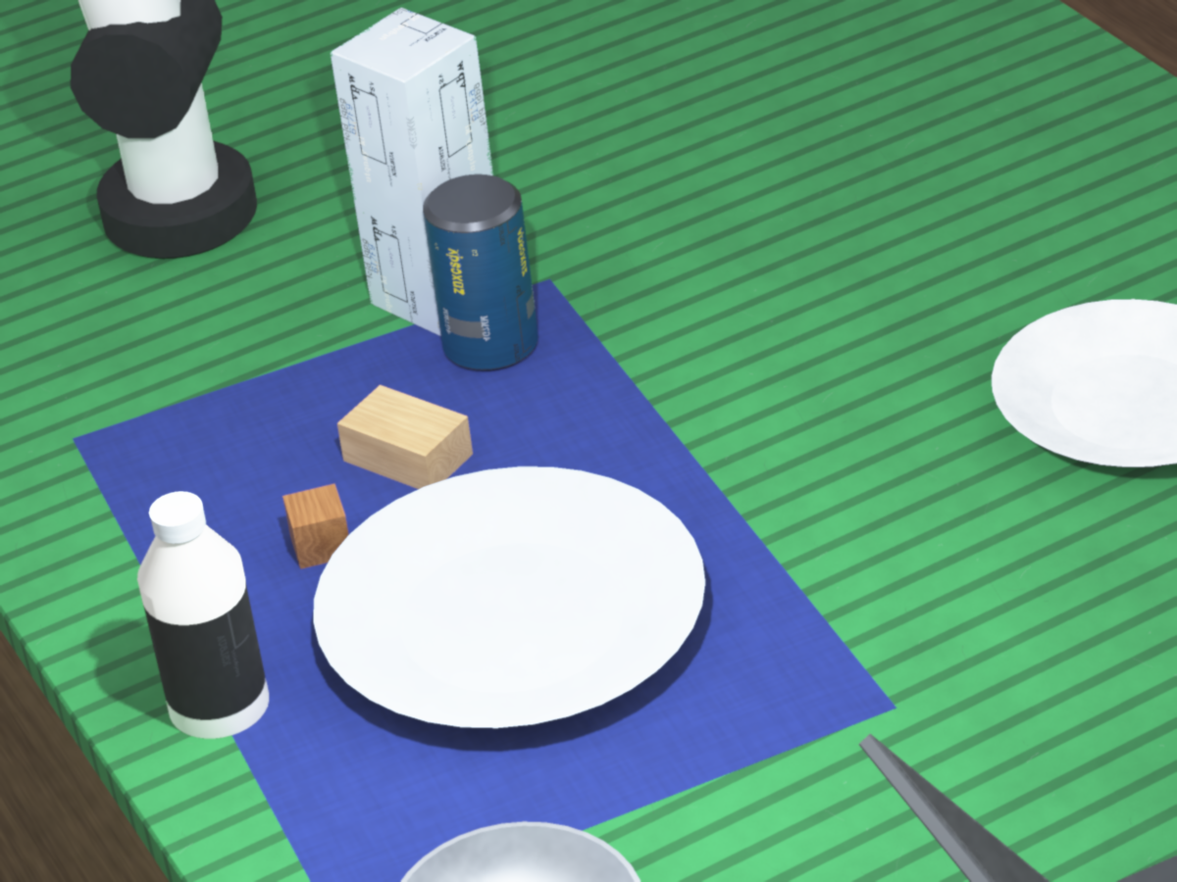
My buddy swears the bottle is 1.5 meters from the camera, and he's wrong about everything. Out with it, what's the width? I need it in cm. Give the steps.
Distance ≈ 178.1 cm
Endpoints: (148, 626), (249, 603)
Apparent span = sqrt((249 - 148)^2 + (626 - 603)^2) = 104 px
Focal length ≈ 3070 px
Actual span = distance * apparent span / focal length = 178.1 * 104 / 3070 = 6.0 cm
